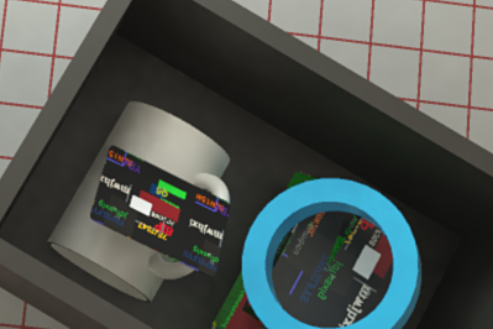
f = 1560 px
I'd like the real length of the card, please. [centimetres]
It's 8.5 centimetres long.
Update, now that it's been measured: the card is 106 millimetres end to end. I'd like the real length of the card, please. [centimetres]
No need to estimate: it's 10.6 centimetres.
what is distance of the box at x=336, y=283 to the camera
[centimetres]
It's 119.7 centimetres away.
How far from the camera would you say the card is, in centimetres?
116.9 centimetres from the camera.
